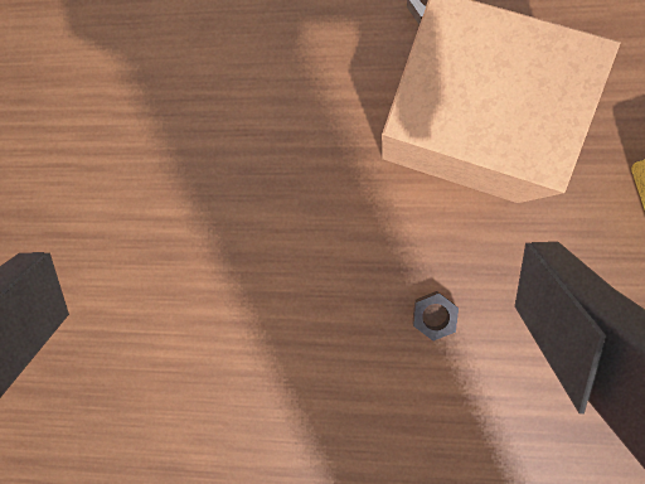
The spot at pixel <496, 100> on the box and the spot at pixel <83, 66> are 21 centimeters apart.
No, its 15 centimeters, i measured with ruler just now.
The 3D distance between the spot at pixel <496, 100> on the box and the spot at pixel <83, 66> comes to 15 centimeters.
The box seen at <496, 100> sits 12 centimeters from the camera.
